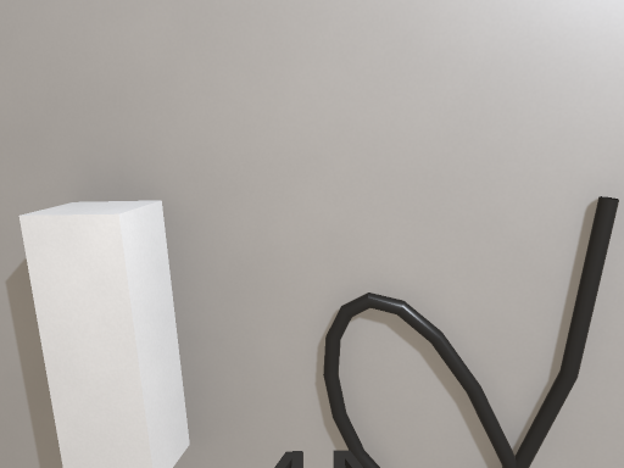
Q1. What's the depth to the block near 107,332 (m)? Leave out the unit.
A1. 0.137

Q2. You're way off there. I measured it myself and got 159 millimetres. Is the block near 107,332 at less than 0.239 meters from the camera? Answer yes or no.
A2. Yes

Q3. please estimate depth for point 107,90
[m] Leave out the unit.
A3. 0.169

